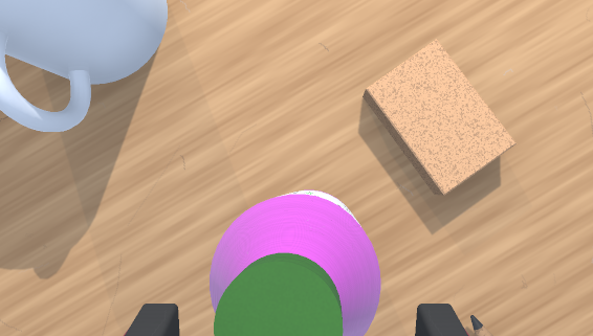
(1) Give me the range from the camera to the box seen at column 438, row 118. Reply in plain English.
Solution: About 23.7 centimetres from the camera.
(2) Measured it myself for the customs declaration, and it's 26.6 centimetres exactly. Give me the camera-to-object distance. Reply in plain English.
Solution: 26.6 centimetres from the camera.
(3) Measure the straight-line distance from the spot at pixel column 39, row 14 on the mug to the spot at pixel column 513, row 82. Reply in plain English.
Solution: Straight line: 27.6 centimetres.
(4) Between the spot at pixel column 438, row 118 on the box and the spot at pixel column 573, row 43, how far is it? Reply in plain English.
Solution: Straight line: 11.5 centimetres.
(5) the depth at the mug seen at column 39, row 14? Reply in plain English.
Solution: 20.6 centimetres.
